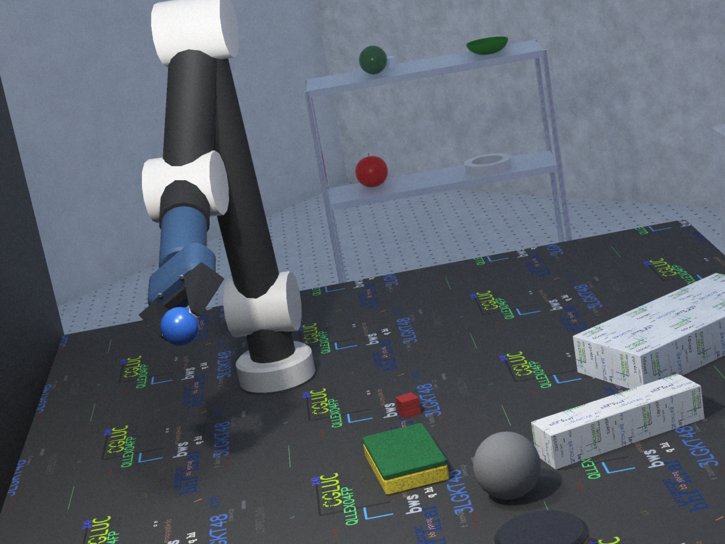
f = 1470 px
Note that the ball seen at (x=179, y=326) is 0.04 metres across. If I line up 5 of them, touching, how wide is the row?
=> 0.2 metres.
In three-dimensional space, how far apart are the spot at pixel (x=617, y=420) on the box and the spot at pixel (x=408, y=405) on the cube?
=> 0.29 metres.
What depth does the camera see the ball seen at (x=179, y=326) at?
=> 1.62 metres.
